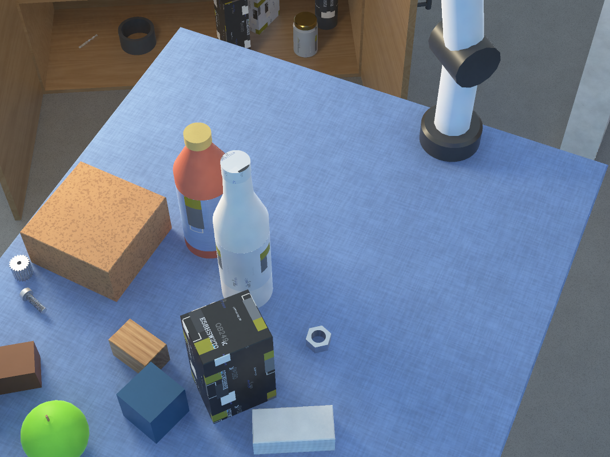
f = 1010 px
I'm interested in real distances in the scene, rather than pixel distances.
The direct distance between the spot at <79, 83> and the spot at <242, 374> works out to 167.4 cm.
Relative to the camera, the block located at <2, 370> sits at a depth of 108.3 cm.
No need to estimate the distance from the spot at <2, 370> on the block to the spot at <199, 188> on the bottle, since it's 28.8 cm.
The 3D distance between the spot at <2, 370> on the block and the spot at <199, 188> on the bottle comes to 28.8 cm.
